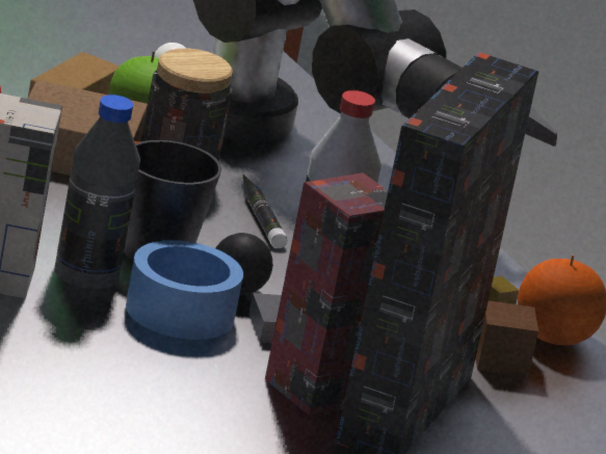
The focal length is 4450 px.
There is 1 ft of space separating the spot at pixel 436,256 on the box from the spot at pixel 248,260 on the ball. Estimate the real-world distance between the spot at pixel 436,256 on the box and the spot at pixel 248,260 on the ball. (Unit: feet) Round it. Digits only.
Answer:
1
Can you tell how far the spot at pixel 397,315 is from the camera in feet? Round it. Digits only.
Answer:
11
